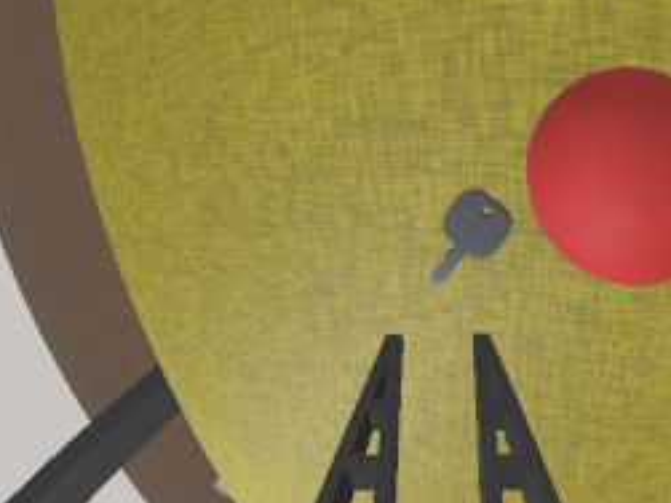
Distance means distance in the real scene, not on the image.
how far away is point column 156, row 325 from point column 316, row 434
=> ~14.8 cm
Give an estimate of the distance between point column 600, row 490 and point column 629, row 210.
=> ~17.2 cm
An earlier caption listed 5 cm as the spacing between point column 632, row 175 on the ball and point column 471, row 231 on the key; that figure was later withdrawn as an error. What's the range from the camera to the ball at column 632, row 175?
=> ~7.4 cm
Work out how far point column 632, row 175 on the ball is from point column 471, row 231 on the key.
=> ~8.3 cm
